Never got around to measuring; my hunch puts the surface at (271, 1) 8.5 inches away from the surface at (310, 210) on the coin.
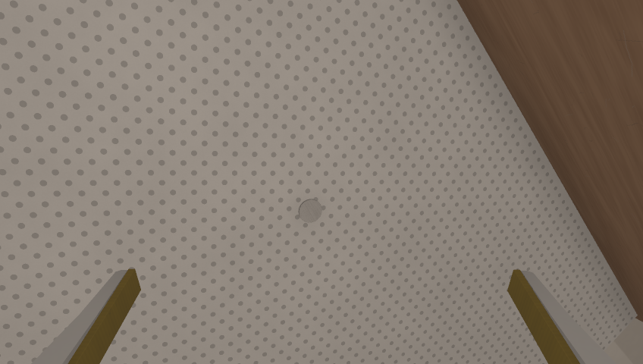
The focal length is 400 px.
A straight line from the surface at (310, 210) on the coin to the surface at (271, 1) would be 5.8 inches long.
